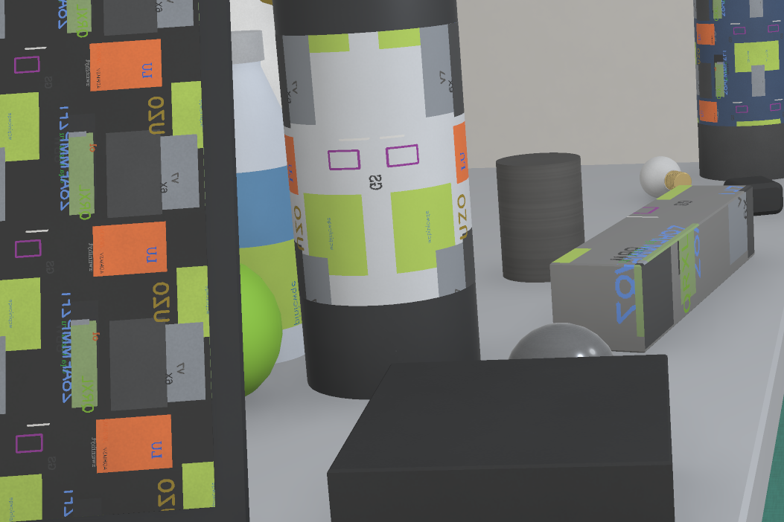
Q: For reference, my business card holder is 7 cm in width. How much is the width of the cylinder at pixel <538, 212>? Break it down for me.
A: Depth ≈ 81.3 cm
Edge pixels: (500, 220), (583, 215)
Size in the image = √((583 − 500)² + (220 − 215)²) = 83 px
Focal length ≈ 1510 px
True size = depth × size in the image / focal length = 81.3 × 83 / 1510 = 4.5 cm
